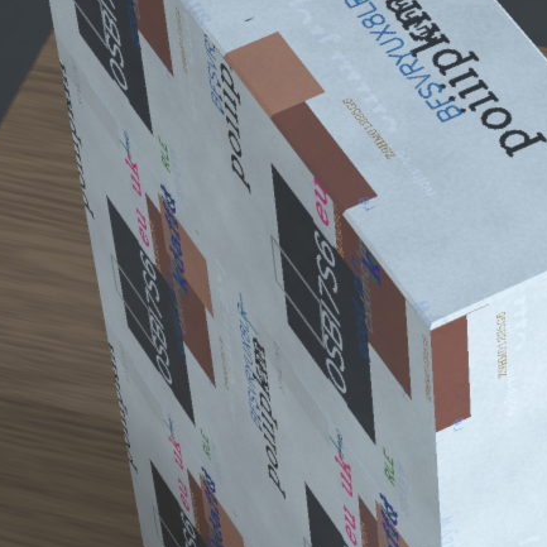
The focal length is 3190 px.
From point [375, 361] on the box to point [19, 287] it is 375 mm.
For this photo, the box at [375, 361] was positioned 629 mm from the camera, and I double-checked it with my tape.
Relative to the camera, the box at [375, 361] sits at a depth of 629 mm.
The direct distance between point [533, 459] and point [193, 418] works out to 174 mm.
